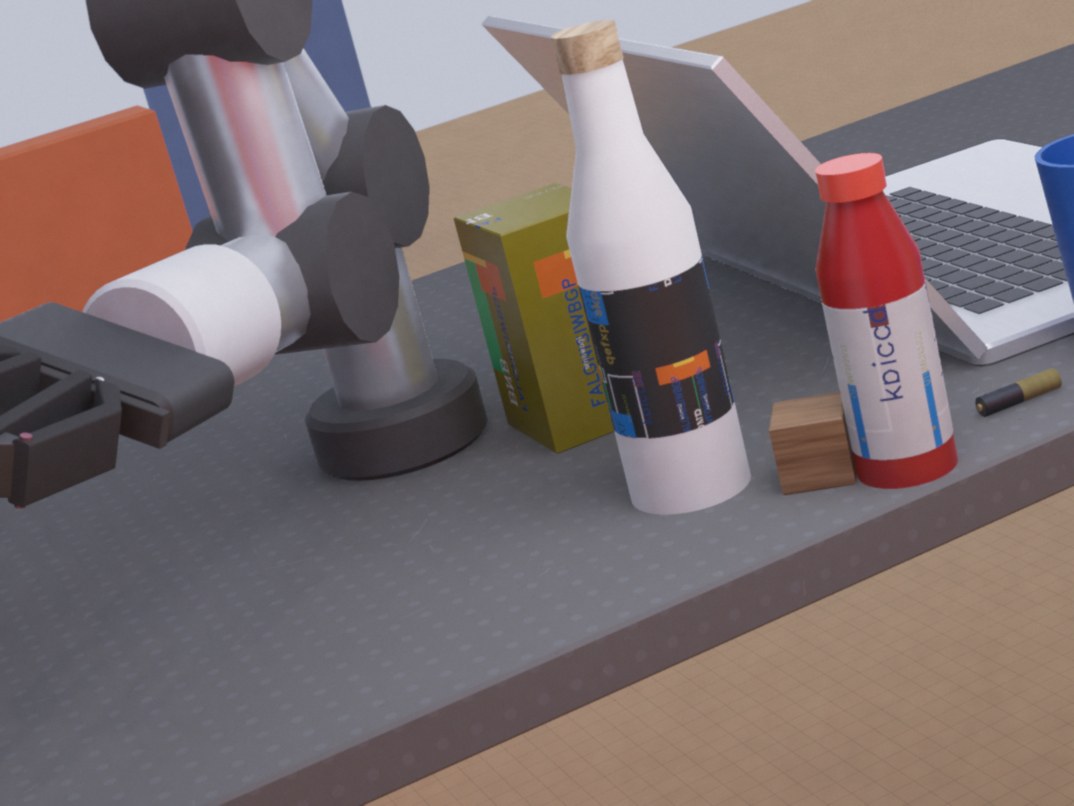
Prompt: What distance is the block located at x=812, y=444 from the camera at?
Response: 91.9 centimetres

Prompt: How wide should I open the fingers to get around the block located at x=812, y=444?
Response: 3.5 centimetres

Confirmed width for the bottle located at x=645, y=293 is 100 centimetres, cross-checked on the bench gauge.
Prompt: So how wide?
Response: About 5.9 centimetres, going by the photo. Is 100 centimetres a typo?

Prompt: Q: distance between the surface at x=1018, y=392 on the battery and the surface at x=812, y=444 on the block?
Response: 11.7 centimetres

